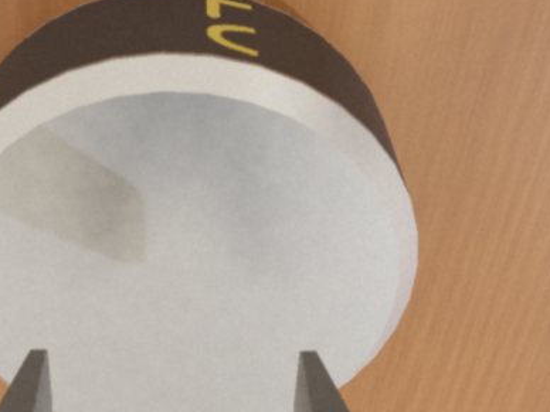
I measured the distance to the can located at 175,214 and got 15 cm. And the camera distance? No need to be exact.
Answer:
15 cm
